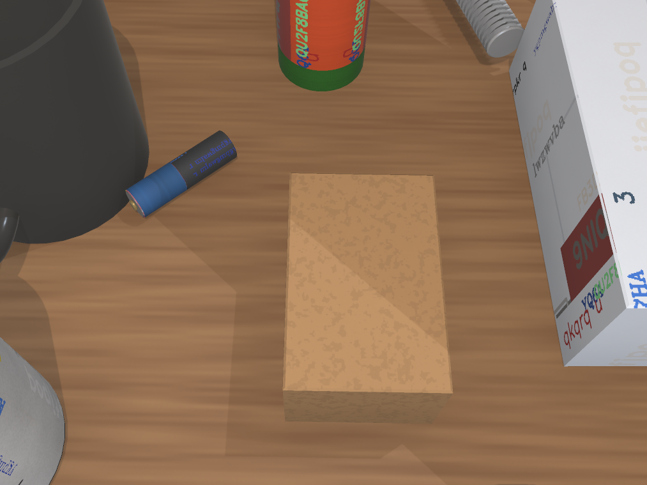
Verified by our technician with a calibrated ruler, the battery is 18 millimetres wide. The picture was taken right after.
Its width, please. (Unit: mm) 18 millimetres
